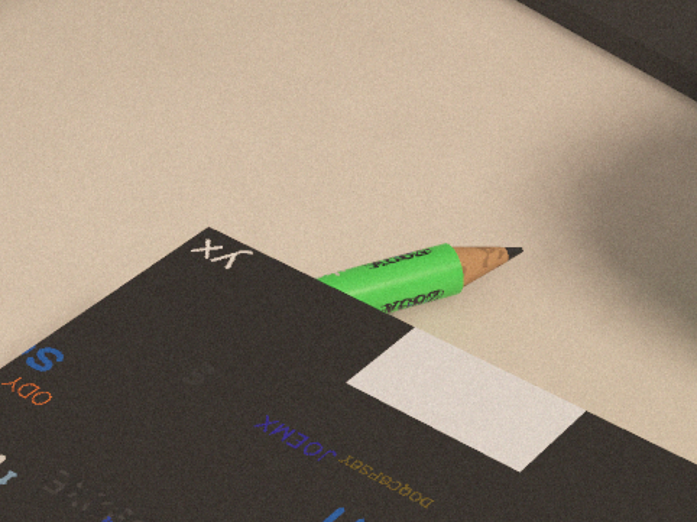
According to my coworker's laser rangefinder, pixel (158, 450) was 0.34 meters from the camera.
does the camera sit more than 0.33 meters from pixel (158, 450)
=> Yes
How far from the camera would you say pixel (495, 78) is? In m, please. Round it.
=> 0.51 meters
